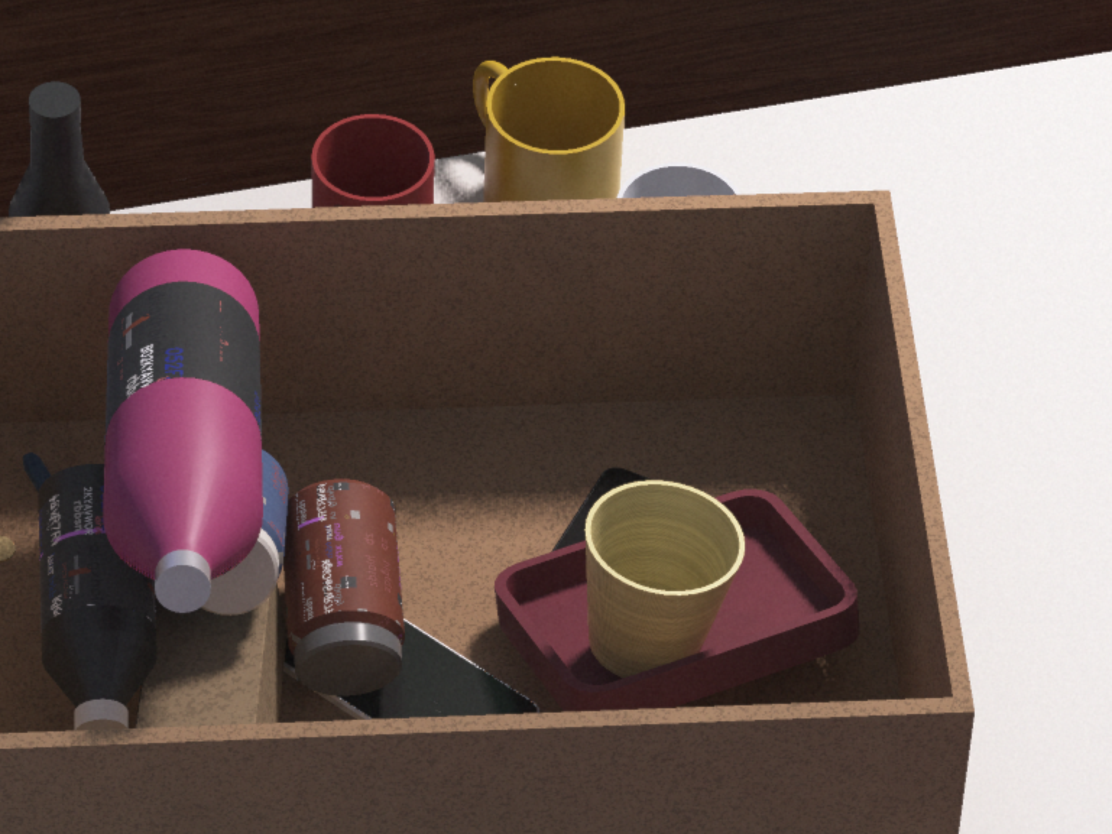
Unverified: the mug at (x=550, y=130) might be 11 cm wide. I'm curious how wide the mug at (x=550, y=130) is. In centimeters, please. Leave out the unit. 8
